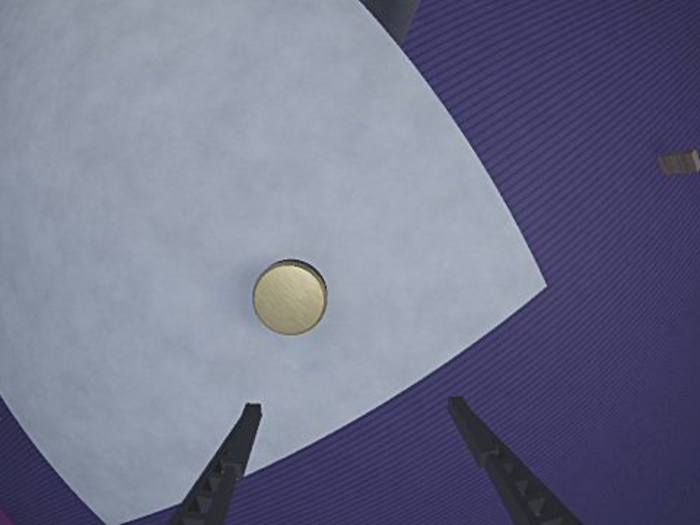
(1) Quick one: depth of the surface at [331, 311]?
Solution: 429 millimeters
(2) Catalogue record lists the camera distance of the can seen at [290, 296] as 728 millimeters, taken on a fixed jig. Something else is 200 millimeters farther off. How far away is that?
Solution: 928 millimeters
